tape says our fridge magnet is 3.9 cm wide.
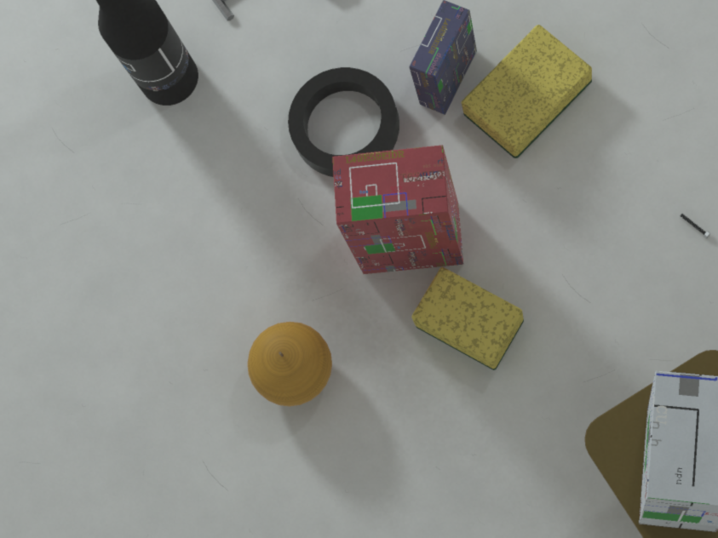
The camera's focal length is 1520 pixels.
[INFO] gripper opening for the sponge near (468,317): 6 cm.
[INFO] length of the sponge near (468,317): 9 cm.
